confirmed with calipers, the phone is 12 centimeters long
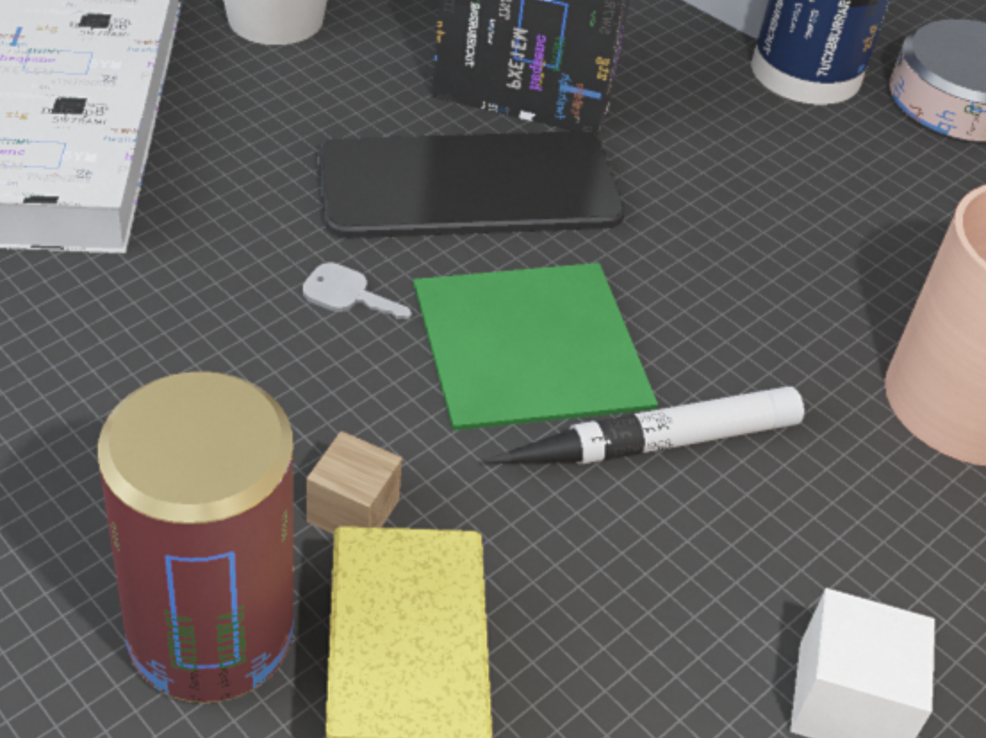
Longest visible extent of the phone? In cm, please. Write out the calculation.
True size: about 12.0 cm (your figure)
So the length is 12.0 cm.
